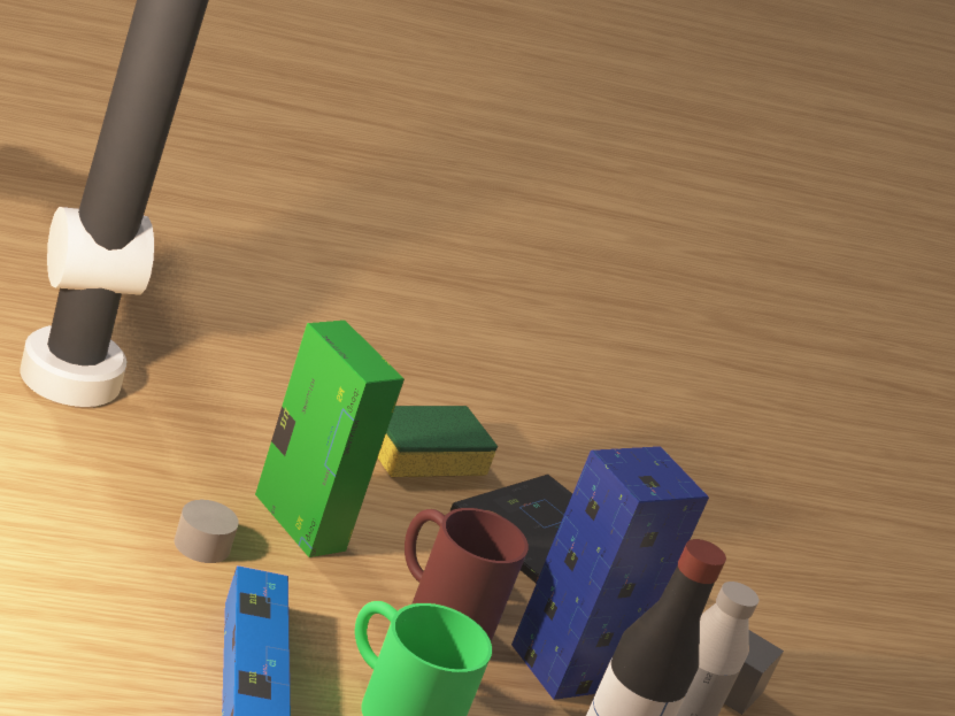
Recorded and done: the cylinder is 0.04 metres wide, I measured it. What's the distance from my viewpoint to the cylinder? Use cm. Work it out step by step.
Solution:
Real size = 4.0 cm (given)
Opposite edges: (178, 523), (232, 539)
Size in pixels = √((232 - 178)² + (539 - 523)²) = 56 px
Focal length ≈ 1910 px
Depth = focal length · real size / size in pixels = 1910 · 4.0 / 56 = 136.4 cm
